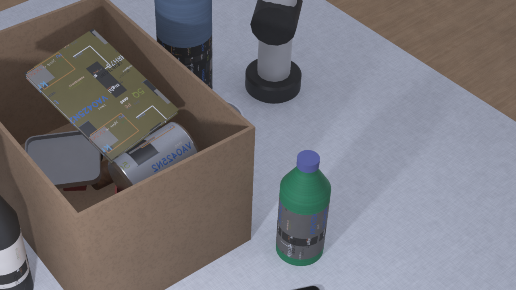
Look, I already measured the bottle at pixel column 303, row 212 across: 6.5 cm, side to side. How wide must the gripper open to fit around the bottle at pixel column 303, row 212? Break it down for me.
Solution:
Physical span = 6.5 cm (your figure)
Answer: 6.5 cm
